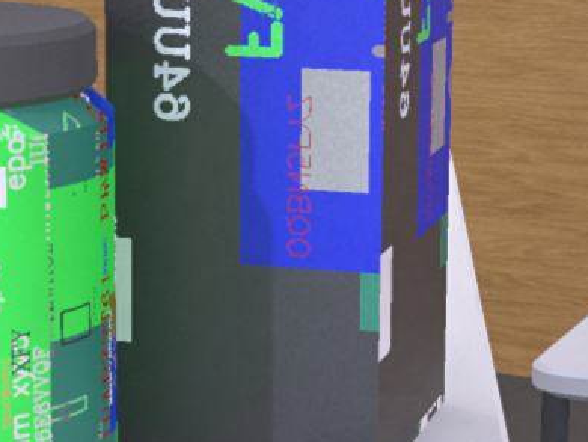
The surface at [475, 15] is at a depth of 376.4 centimetres.
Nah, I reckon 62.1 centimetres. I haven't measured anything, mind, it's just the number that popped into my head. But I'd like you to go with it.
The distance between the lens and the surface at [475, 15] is 376.4 centimetres.
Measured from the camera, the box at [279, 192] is 49.6 centimetres away.
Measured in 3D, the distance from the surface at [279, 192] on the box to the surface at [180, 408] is 5.7 centimetres.
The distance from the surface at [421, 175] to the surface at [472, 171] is 330.2 centimetres.
